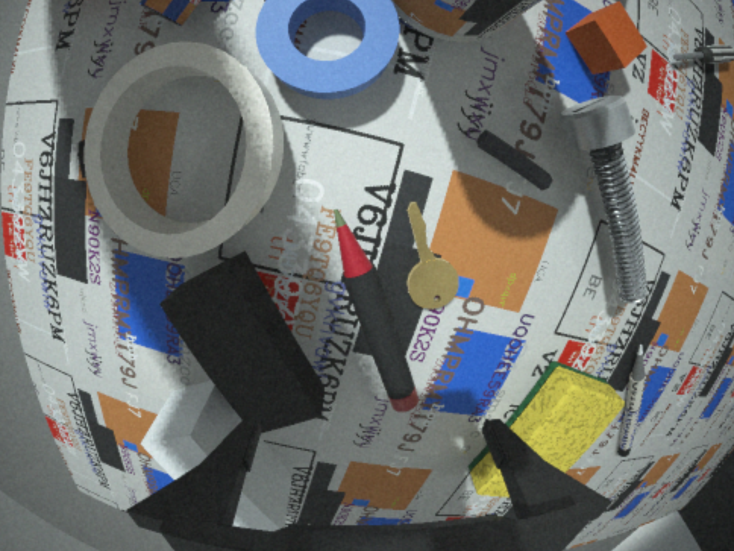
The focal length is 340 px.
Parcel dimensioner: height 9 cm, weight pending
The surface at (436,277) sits 17 cm from the camera.
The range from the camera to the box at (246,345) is 15 cm.
